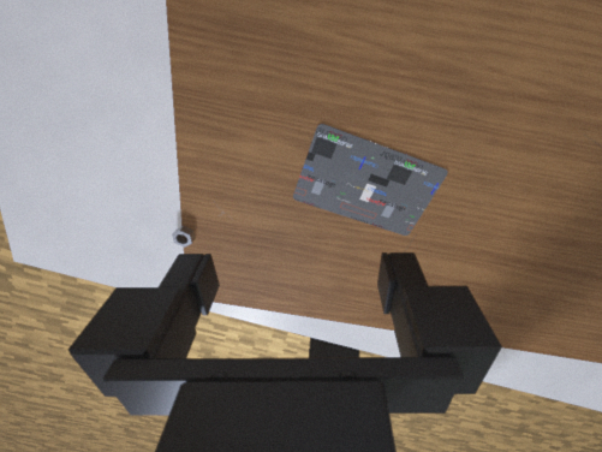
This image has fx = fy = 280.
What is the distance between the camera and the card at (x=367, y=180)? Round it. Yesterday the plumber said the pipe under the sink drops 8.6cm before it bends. The camera is separated from the card at (x=367, y=180) by 18cm.
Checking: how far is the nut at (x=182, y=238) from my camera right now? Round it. Relative to the camera, the nut at (x=182, y=238) sits at a depth of 22cm.
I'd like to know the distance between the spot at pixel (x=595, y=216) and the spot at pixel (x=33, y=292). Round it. The 3D distance between the spot at pixel (x=595, y=216) and the spot at pixel (x=33, y=292) comes to 242cm.
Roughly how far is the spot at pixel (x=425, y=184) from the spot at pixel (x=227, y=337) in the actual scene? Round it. The 3D distance between the spot at pixel (x=425, y=184) and the spot at pixel (x=227, y=337) comes to 194cm.
